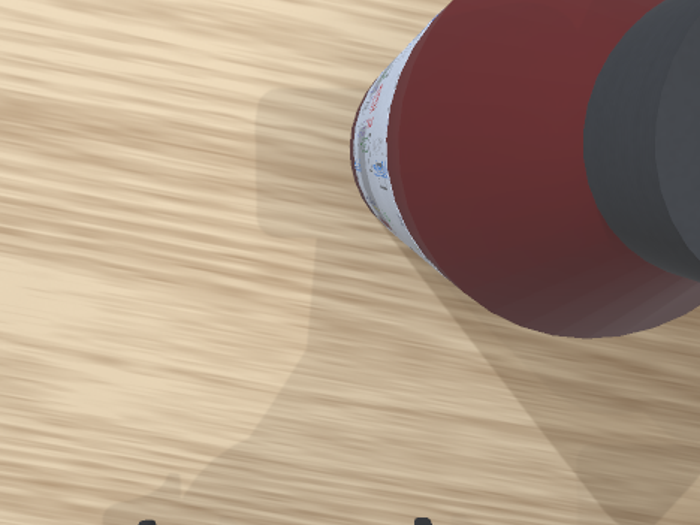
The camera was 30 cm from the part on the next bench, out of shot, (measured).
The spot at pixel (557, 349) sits 19.6 cm from the camera.
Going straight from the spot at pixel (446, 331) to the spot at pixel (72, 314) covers 11.1 cm.
